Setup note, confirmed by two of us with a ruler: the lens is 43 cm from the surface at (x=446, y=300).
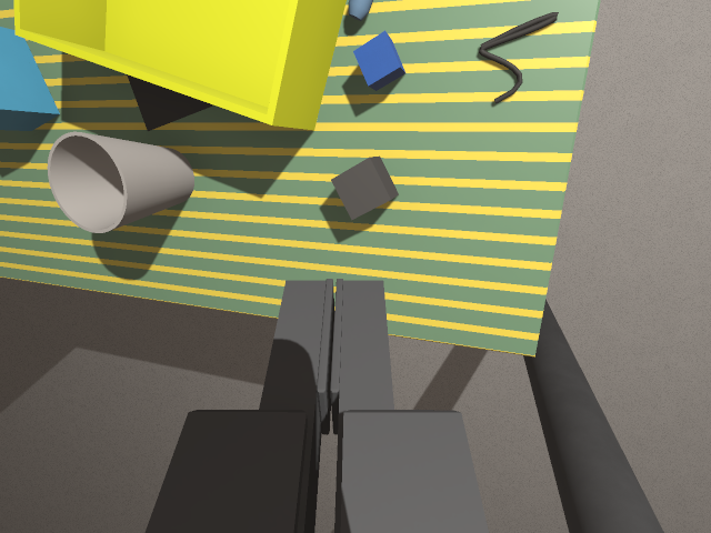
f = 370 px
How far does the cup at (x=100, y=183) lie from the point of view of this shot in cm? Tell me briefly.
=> Depth: 43.4 cm.
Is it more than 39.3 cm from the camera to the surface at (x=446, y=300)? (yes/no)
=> Yes
